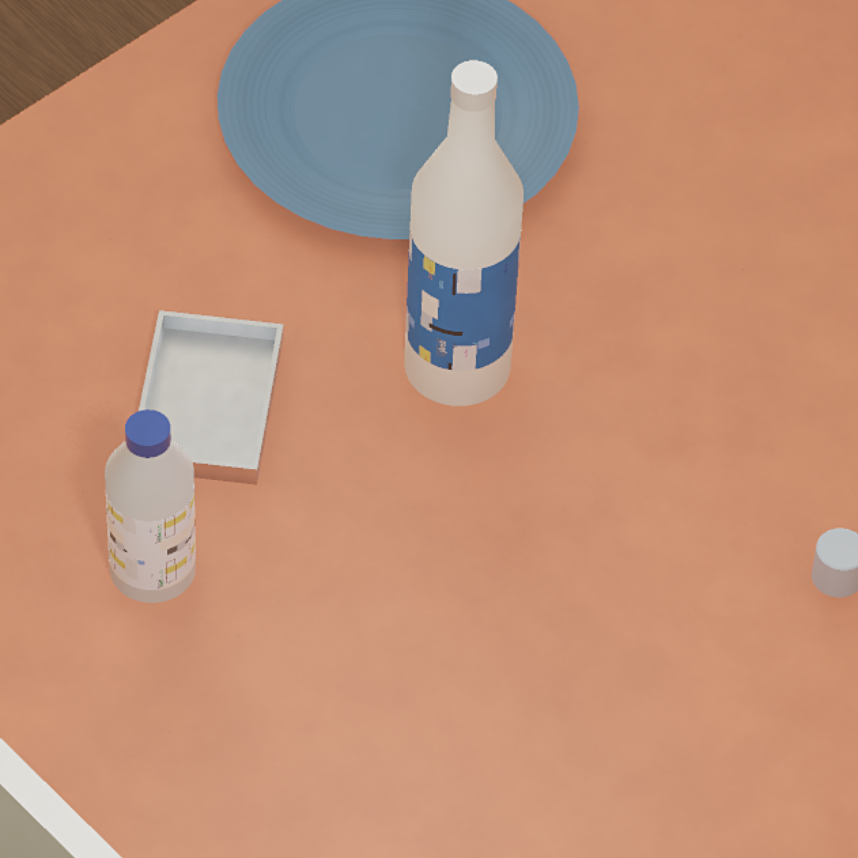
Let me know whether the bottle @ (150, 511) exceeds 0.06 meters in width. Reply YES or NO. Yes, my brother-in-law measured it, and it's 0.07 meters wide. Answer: YES
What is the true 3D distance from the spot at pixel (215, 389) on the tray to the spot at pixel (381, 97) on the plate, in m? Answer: 0.37
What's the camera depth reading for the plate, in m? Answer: 3.78
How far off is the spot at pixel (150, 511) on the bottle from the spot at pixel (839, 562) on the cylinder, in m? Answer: 0.57
